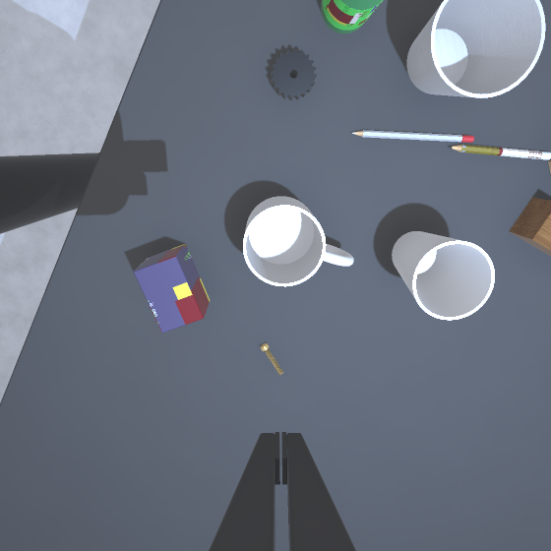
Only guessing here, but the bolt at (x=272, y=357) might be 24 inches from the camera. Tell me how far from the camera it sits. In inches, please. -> The depth is 21.6 inches.
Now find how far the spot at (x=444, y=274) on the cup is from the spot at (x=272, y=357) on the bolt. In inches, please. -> approx 8.4 inches
